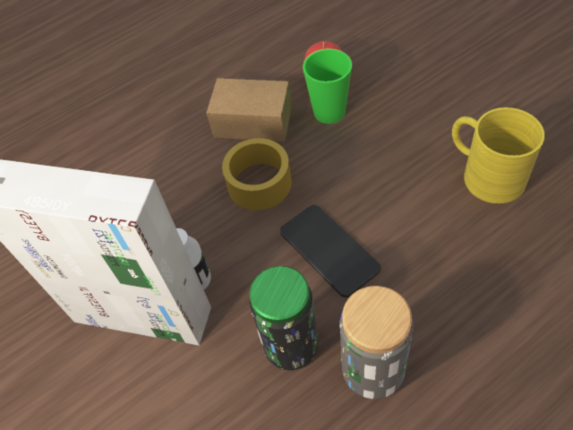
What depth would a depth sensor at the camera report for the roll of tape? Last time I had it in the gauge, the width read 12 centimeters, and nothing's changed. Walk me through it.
True size ≈ 12.0 cm, as given
Edges: (225, 182), (289, 166)
Size in the image = √((289 − 225)² + (182 − 166)²) = 66 px
Focal length ≈ 610 px
Distance = focal length × true size / size in the image = 610 × 12.0 / 66 = 110.9 cm
